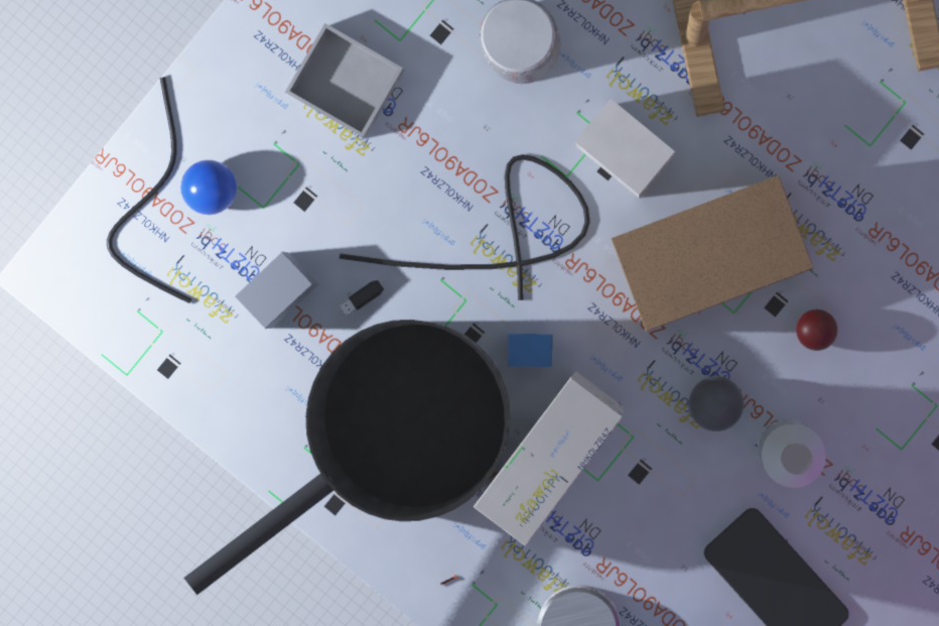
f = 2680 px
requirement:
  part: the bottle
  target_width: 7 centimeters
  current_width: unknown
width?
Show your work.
Depth ~ 263.7 cm
Edge pixels: (766, 428), (816, 478)
Size in the image = sqrt((816 - 766)**2 + (478 - 428)**2) = 71 px
Real size = depth * size in the image / focal length = 263.7 * 71 / 2680 = 7.0 cm
